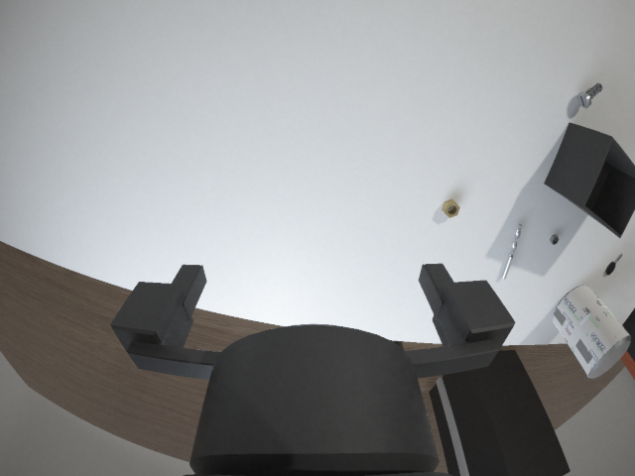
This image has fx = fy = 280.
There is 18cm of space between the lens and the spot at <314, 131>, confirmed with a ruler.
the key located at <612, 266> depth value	23cm.
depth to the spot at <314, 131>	18cm.
